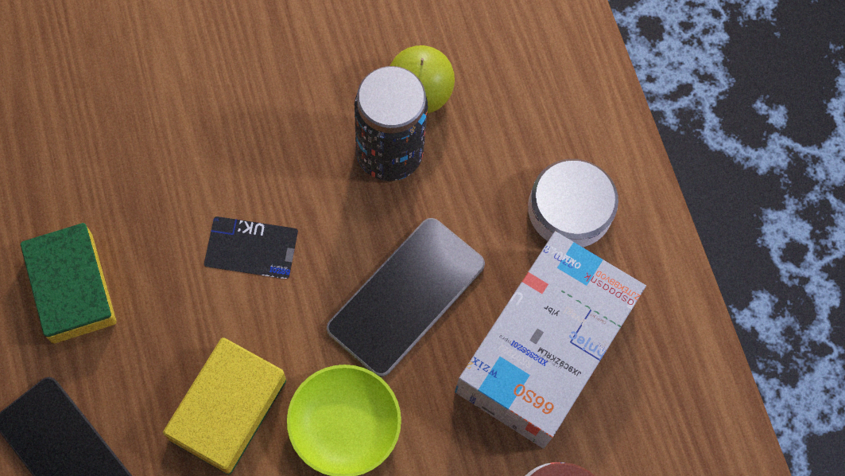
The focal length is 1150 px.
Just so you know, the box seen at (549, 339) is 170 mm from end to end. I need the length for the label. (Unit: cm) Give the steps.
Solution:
Physical size ≈ 17.0 cm (your figure)
So the length is 17.0 cm.
